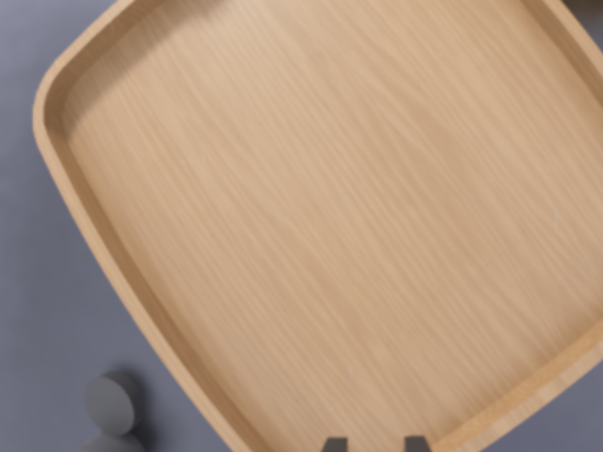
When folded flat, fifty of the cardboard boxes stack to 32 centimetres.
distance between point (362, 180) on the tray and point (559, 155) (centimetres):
8.8
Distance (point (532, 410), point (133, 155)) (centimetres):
21.4
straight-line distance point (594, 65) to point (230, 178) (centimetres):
16.7
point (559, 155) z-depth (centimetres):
17.1
